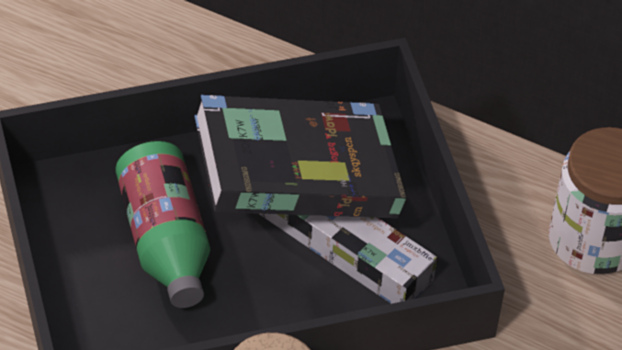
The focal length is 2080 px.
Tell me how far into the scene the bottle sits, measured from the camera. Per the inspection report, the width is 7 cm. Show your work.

True size = 7.0 cm (your figure)
Edge pixels: (133, 234), (199, 215)
Apparent size = sqrt((199 - 133)^2 + (234 - 215)^2) = 69 px
Depth = focal length * true size / apparent size = 2080 * 7.0 / 69 = 211.0 cm
